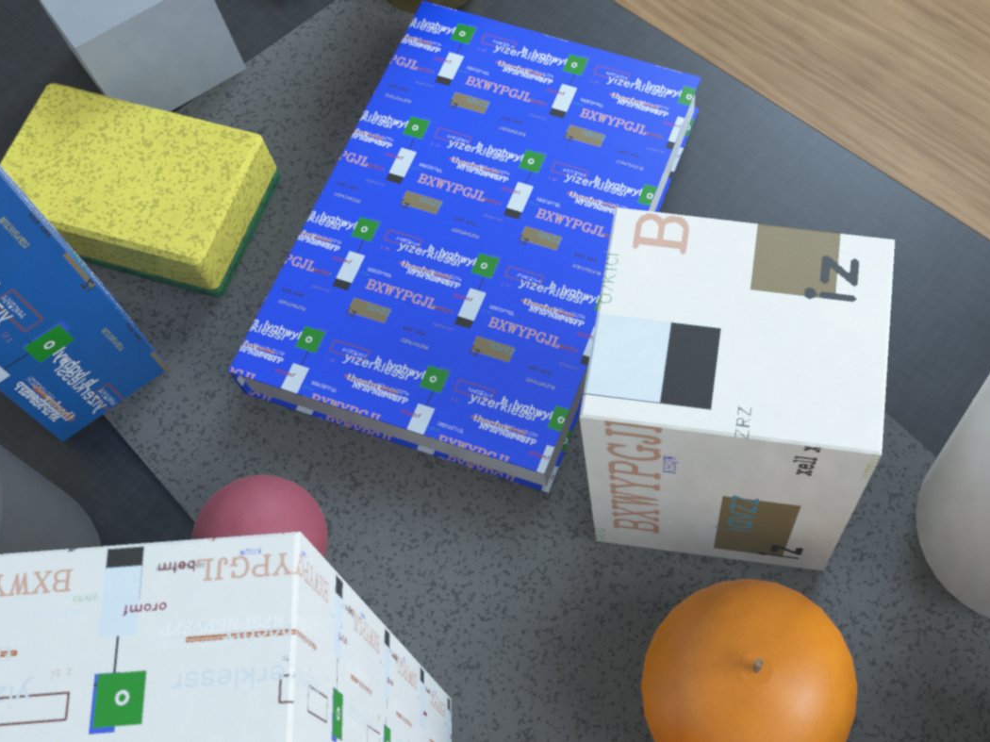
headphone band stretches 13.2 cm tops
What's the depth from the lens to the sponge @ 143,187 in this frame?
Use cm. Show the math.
Actual span ≈ 10.0 cm
Opposite edges: (5, 154), (259, 222)
Span in the image = sqrt((259 - 5)^2 + (222 - 154)^2) = 263 px
Focal length ≈ 1230 px
Depth = focal length * actual span / span in the image = 1230 * 10.0 / 263 = 46.8 cm
